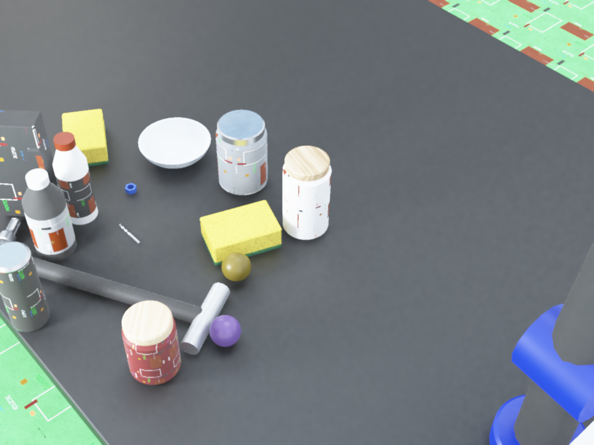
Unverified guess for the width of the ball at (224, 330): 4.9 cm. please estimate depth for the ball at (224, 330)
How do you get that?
Real span ≈ 4.1 cm
Edges: (209, 330), (240, 330)
Span in the image = 240 − 209 = 31 px
Focal length ≈ 840 px
Depth = focal length × real span ÷ span in the image = 840 × 4.1 ÷ 31 = 111.1 cm
